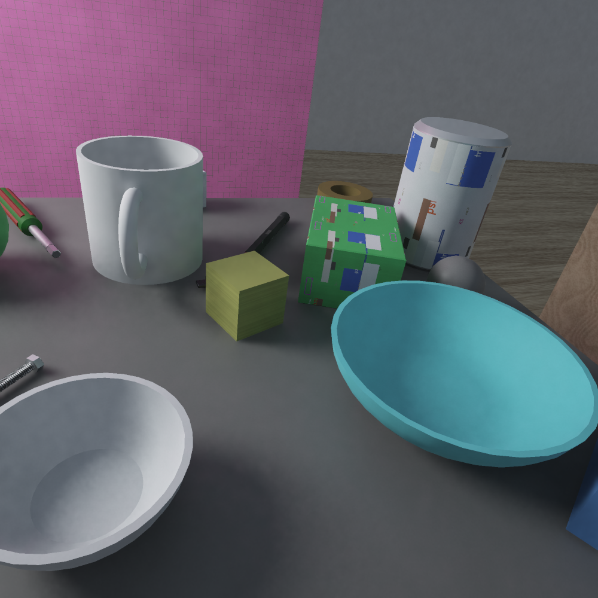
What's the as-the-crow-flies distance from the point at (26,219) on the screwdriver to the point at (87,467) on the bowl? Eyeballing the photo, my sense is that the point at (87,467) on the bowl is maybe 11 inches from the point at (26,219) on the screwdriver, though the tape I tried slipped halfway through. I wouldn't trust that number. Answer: Approx. 9 inches
